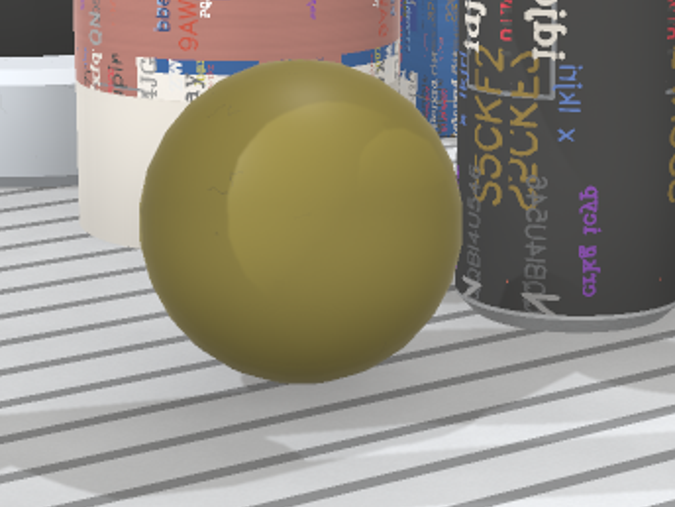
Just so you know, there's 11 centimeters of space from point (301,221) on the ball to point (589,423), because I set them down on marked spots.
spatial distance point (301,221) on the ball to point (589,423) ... 11 centimeters
